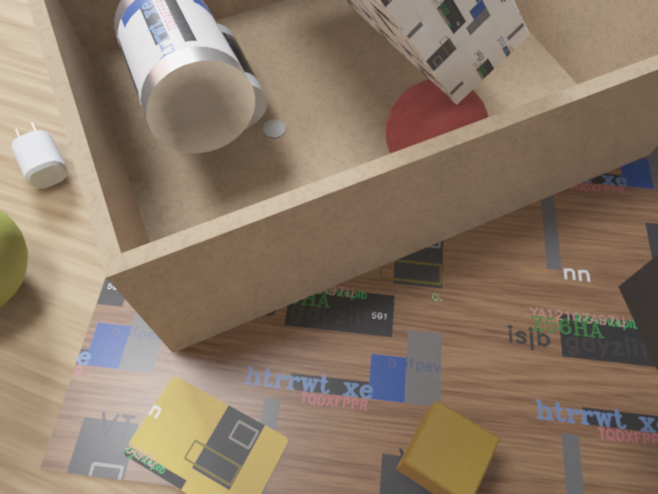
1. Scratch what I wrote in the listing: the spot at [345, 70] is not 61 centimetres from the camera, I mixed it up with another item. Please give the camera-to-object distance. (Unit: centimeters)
46.7 centimetres
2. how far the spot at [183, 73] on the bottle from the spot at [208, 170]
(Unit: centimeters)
11.6 centimetres
